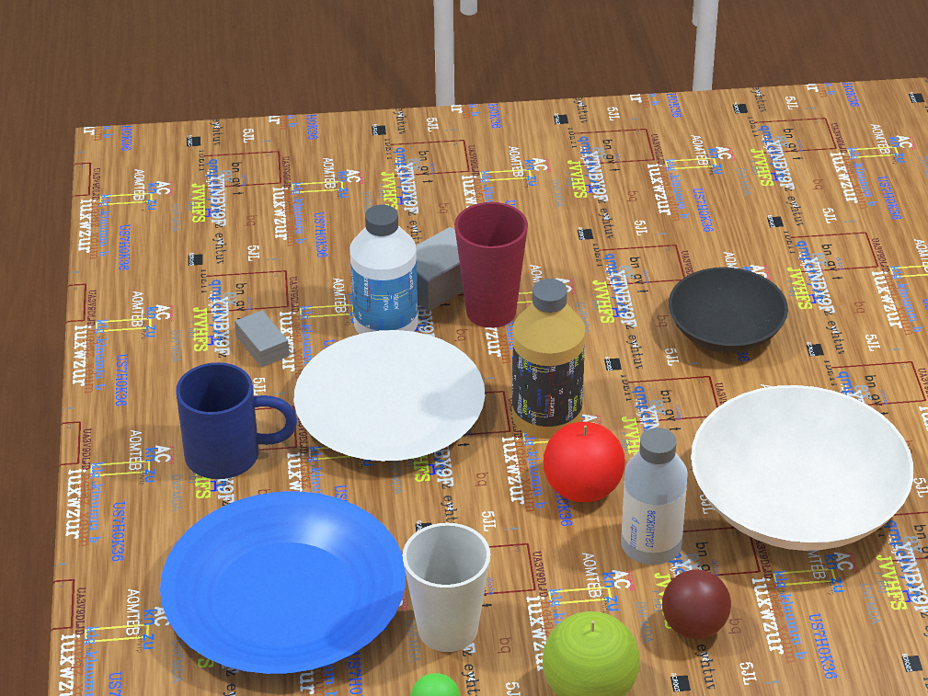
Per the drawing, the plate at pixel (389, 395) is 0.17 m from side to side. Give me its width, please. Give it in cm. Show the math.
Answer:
True size ~ 17.0 cm (as stated)
No estimate is needed, so the answer is 17.0 cm.
